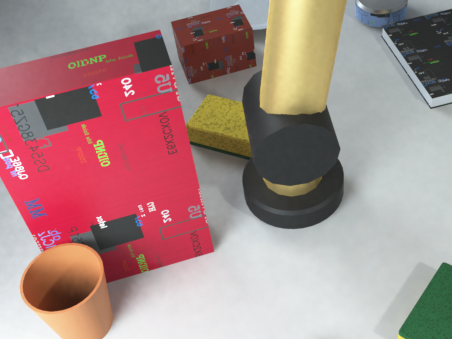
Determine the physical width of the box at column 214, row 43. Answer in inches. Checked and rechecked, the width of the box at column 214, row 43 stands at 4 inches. 4 inches
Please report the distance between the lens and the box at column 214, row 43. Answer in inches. 34 inches
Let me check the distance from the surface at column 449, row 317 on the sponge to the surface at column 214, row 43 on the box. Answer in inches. 18 inches
